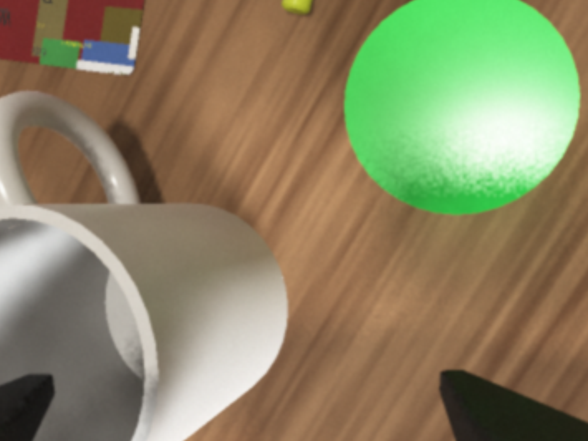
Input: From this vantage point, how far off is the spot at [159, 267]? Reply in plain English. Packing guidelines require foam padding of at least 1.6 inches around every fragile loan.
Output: The spot at [159, 267] has a depth from the camera of 5.8 inches.
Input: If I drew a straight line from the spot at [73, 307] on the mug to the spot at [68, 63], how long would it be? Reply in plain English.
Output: The distance from the spot at [73, 307] on the mug to the spot at [68, 63] is 3.6 inches.
